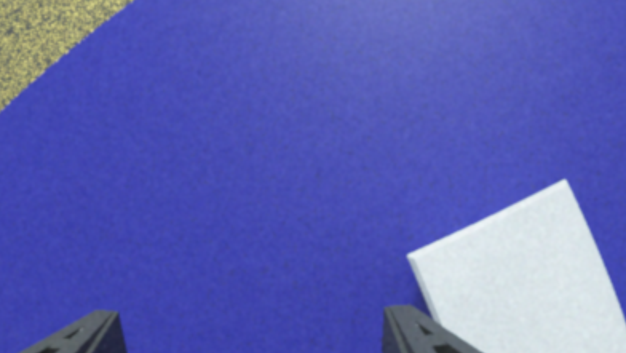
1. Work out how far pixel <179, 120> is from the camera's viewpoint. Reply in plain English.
The scene depth at pixel <179, 120> is 17.8 cm.
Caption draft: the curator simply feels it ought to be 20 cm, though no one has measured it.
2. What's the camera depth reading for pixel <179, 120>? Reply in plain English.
The distance from the camera to pixel <179, 120> is 17.8 cm.
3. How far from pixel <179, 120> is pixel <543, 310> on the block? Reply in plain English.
From pixel <543, 310> on the block to pixel <179, 120> it is 14.5 cm.
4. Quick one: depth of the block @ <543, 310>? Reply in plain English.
The distance from the camera to the block @ <543, 310> is 9.1 cm.
